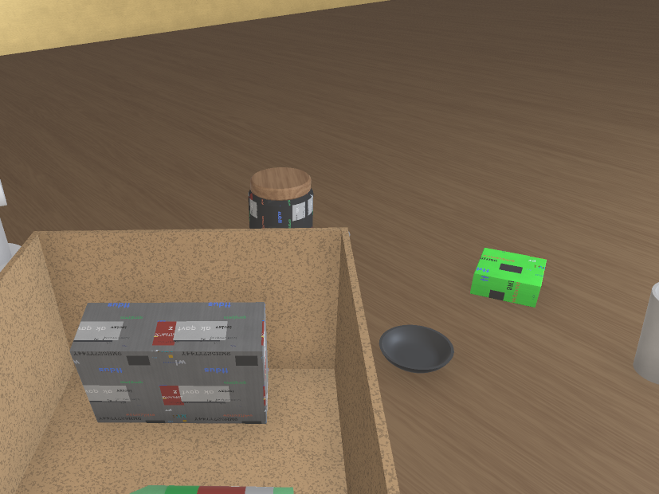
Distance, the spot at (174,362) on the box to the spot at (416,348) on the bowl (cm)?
29 cm
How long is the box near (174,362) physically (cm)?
17 cm
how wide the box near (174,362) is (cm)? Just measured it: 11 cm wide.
11 cm
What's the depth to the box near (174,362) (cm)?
45.8 cm
